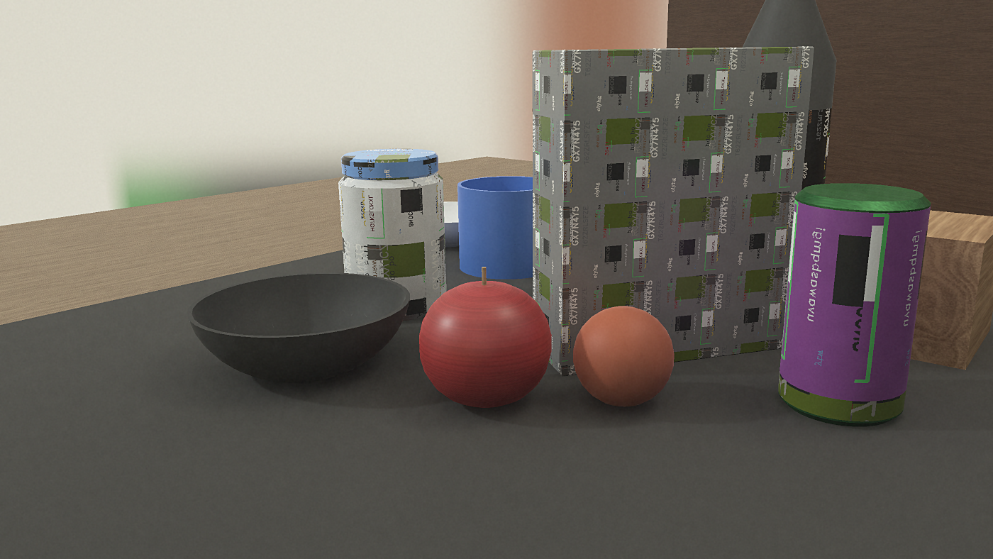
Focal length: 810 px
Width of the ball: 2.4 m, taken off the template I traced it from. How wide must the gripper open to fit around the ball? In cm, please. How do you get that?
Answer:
2.4 m can't be right, so I'll go by the picture.
Distance ≈ 44.5 cm
Edges: (587, 320), (659, 391)
Apparent size = √((659 - 587)² + (391 - 320)²) = 101 px
True size = distance × apparent size / focal length = 44.5 × 101 / 810 = 5.5 cm
